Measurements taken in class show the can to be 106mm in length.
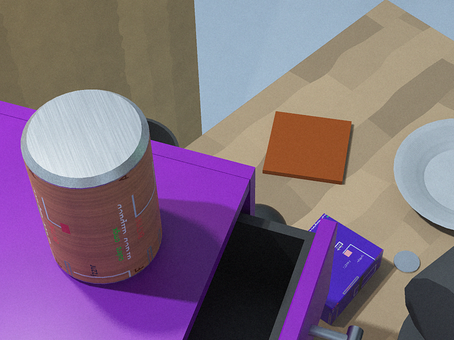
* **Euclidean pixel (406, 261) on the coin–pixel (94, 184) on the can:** 371mm.
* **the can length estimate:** 106mm.
